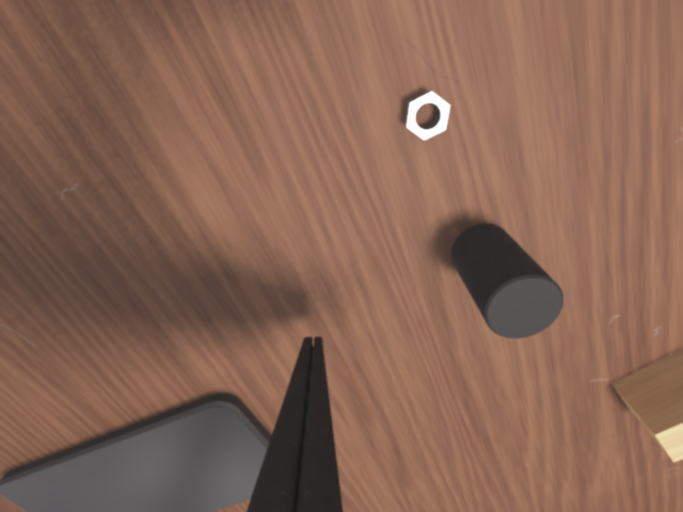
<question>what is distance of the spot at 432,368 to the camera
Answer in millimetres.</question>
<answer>182</answer>
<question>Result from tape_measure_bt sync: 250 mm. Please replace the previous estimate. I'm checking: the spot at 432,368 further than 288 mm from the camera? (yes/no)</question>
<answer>no</answer>
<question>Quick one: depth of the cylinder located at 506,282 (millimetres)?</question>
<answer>154</answer>
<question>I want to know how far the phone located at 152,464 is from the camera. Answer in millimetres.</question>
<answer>277</answer>
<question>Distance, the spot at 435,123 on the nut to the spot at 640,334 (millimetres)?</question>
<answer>195</answer>
